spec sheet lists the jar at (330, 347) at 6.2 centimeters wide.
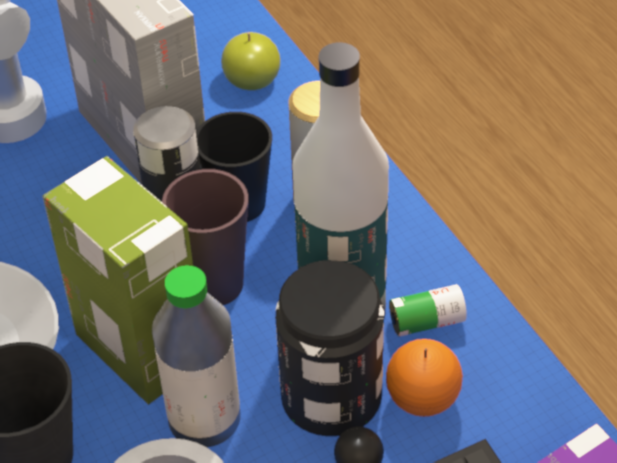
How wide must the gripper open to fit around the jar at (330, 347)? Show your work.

Physical size ≈ 6.2 cm (as stated)
No estimate is needed, so the answer is 6.2 cm.
